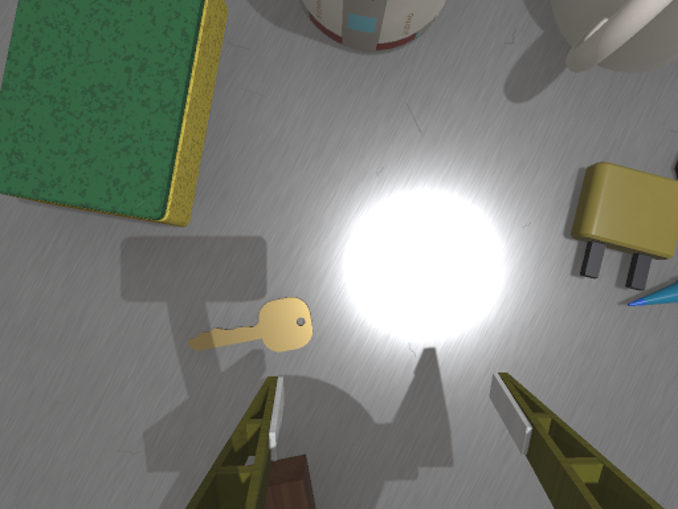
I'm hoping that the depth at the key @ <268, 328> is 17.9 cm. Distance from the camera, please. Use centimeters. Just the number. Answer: 19.2
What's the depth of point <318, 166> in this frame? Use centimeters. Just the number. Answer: 19.8
